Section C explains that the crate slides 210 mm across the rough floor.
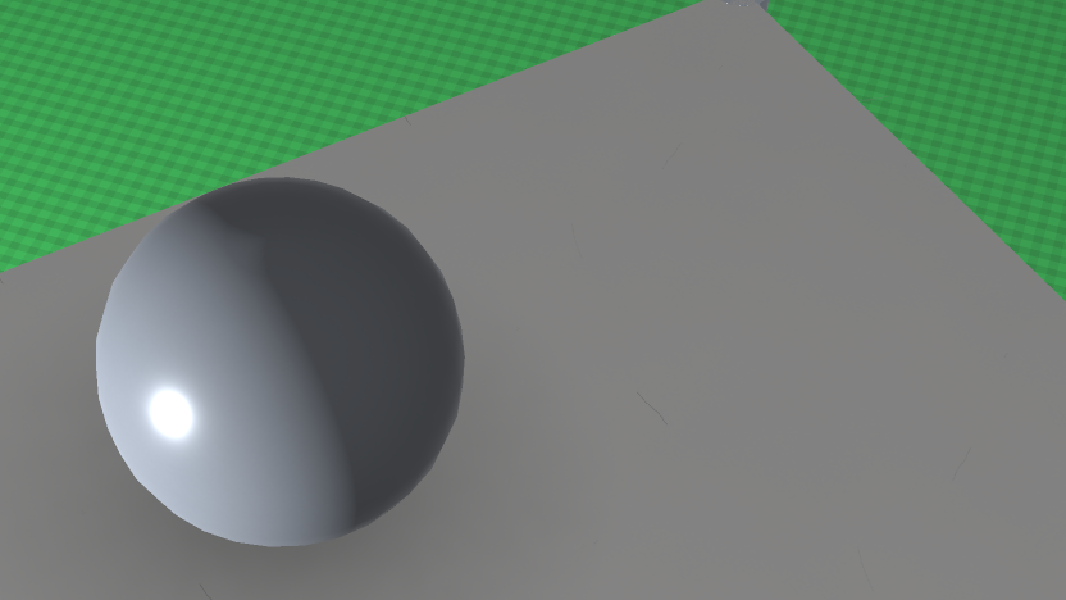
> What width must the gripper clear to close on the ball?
65 mm or so.
